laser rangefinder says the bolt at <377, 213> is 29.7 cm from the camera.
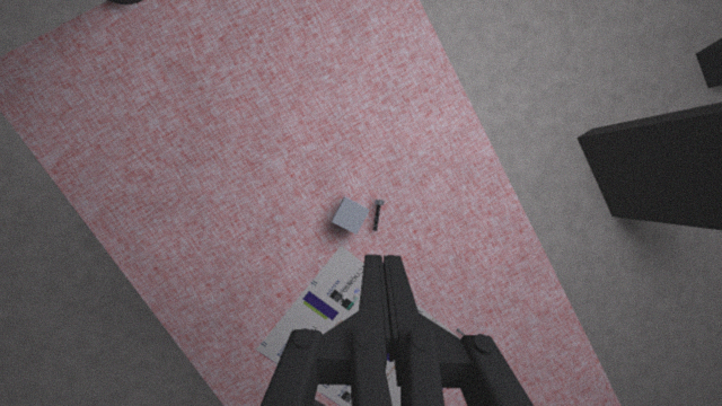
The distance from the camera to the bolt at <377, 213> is 29.7 cm.
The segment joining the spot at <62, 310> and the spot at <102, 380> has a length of 29.5 cm.
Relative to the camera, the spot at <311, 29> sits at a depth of 28 cm.
